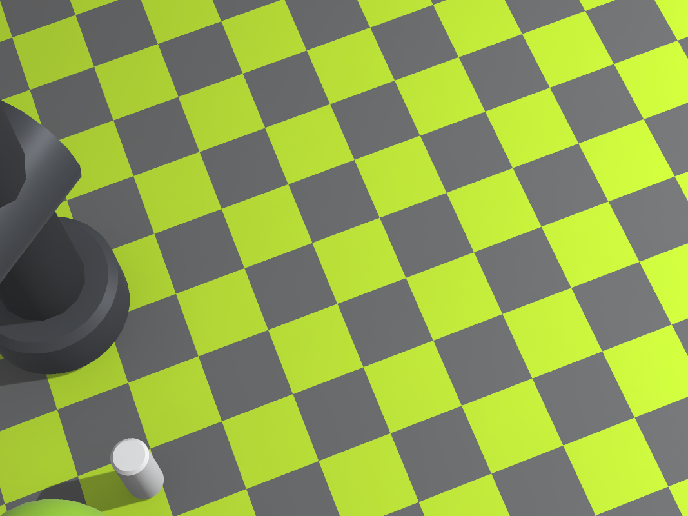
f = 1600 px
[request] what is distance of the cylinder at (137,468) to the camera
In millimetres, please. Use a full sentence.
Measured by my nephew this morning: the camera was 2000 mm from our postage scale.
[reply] The cylinder at (137,468) sits 729 mm from the camera.
